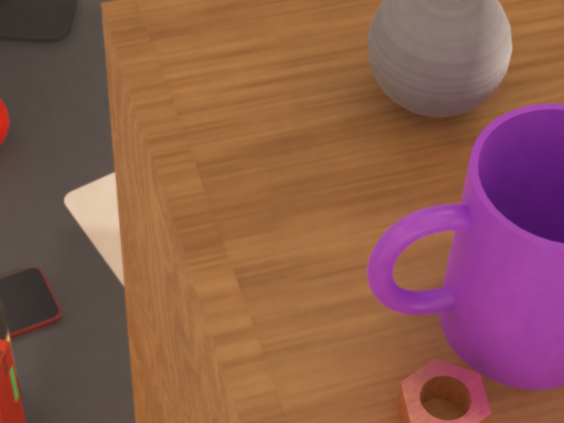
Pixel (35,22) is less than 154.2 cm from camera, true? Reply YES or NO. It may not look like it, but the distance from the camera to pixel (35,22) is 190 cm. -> NO
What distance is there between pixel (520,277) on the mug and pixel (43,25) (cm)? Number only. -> 138.8
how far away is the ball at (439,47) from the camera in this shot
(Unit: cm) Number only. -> 72.4
